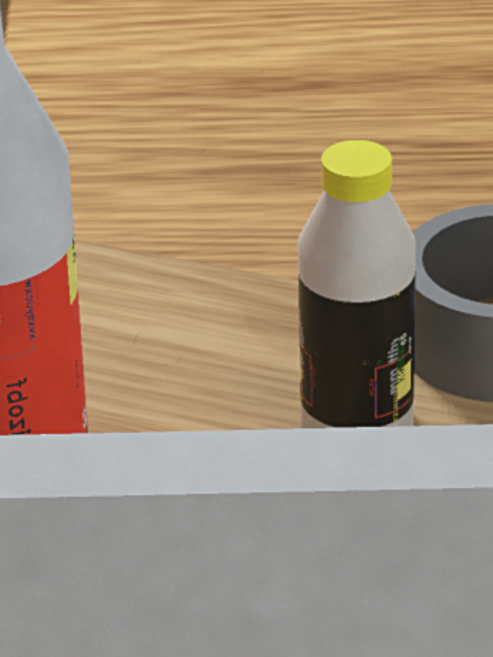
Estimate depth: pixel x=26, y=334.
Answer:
roughly 45.9 inches
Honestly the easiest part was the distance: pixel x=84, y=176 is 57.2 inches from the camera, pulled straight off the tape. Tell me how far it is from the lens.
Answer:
57.2 inches
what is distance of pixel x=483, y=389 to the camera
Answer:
roughly 50.5 inches
